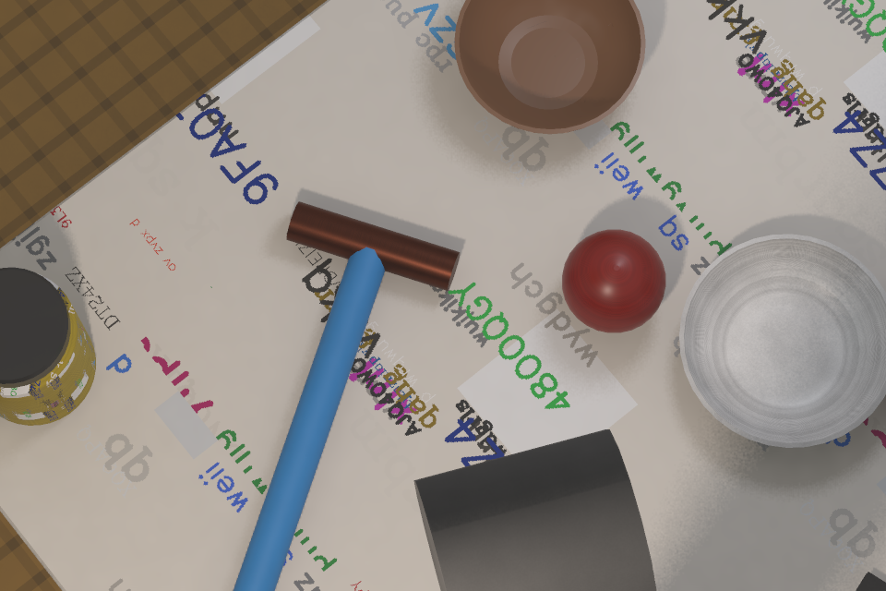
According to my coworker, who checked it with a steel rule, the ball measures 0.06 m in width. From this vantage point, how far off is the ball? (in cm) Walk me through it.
Real size = 6.0 cm (given)
Edge pixels: (562, 281), (665, 281)
Size in the image = 665 - 562 = 103 px
Focal length ~ 2830 px
Distance = focal length * real size / size in the image = 2830 * 6.0 / 103 = 164.9 cm
